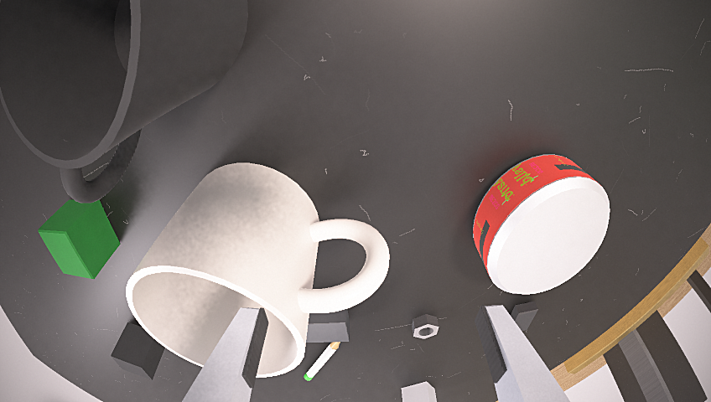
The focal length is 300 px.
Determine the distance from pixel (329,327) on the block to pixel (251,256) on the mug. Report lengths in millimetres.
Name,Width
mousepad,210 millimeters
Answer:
118 millimeters.
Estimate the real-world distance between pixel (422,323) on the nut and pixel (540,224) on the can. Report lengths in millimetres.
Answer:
124 millimeters.
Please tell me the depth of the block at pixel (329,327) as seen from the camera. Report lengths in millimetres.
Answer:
198 millimeters.
